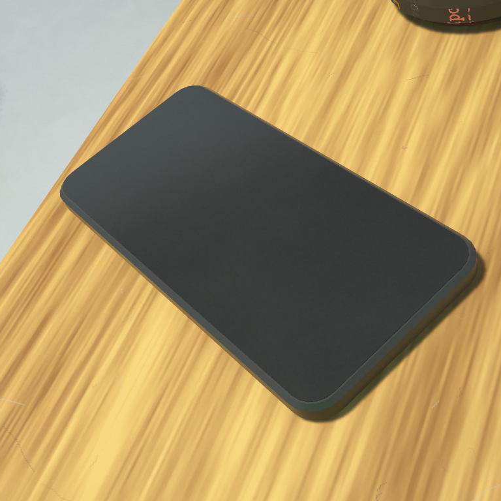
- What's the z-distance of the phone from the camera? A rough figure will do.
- 25 cm.
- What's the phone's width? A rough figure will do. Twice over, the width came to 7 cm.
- 7 cm.
